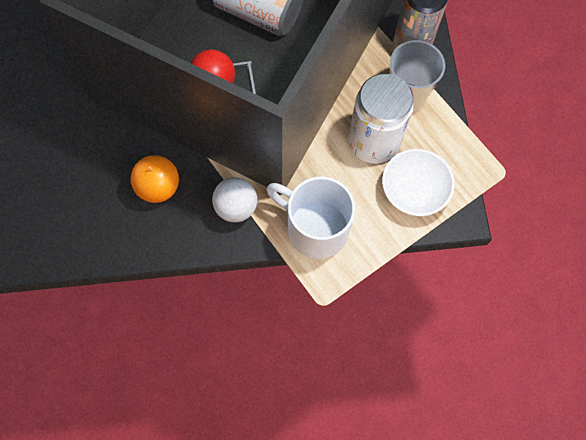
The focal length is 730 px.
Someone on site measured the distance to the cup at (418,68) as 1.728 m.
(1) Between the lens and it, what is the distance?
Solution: 1.728 m
